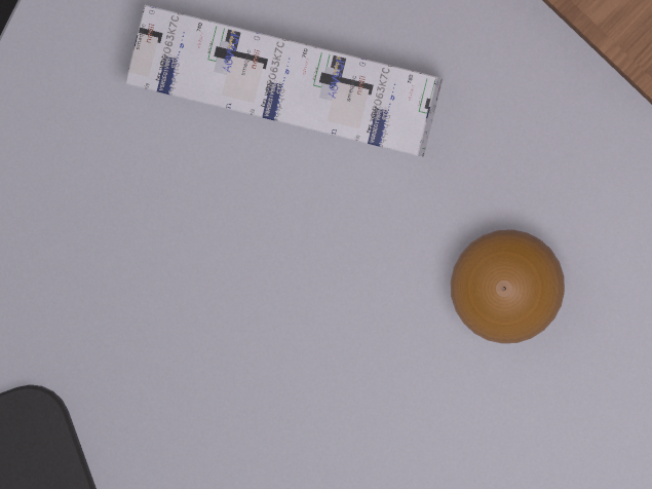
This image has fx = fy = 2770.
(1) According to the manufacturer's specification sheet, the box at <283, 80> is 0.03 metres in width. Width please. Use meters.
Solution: 0.03 metres.
